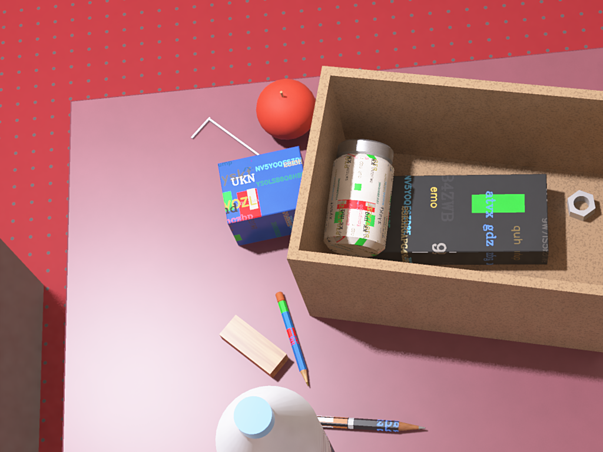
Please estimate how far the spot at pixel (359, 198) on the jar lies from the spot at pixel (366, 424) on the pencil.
0.22 metres

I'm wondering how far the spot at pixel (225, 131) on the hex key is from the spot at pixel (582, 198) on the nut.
0.39 metres

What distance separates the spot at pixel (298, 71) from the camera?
2.19 metres

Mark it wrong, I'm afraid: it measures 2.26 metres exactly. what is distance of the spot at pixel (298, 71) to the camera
2.26 metres

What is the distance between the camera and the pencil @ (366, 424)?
1.38 metres

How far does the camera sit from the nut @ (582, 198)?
1.43 metres

